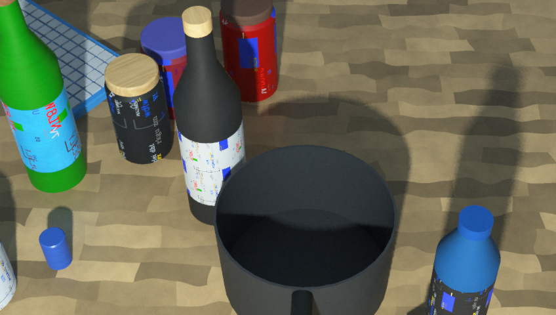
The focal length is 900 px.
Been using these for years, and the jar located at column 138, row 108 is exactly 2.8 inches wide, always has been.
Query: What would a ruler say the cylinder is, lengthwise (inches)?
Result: 2.1 inches
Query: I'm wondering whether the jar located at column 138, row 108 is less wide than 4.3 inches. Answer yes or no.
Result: Yes
